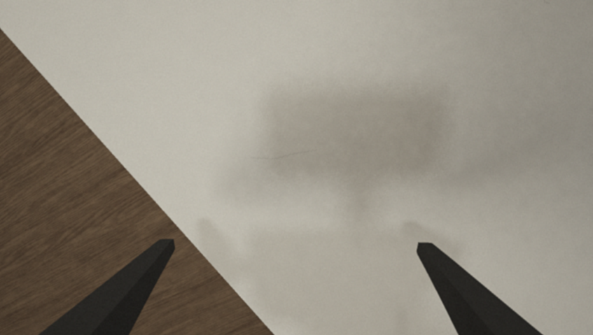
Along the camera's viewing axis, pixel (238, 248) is 15.2 cm out.
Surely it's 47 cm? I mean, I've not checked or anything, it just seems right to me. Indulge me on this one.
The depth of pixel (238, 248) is 15.2 cm.
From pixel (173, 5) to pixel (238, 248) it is 11.6 cm.
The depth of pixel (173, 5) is 10.7 cm.
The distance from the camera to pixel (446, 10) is 10.7 cm.
